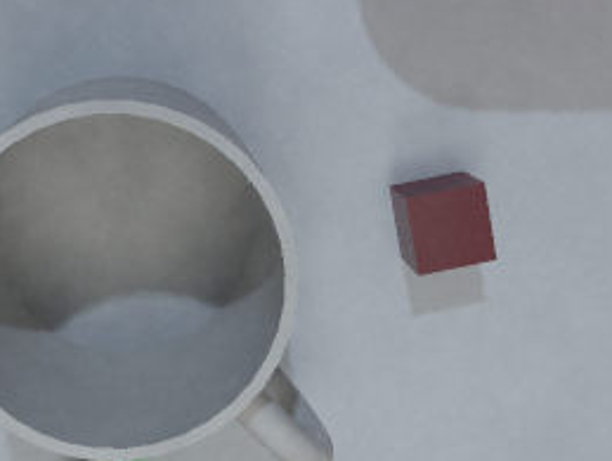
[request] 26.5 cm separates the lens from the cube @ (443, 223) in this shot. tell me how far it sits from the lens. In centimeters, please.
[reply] 26.5
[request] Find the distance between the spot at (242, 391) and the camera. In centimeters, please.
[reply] 21.7
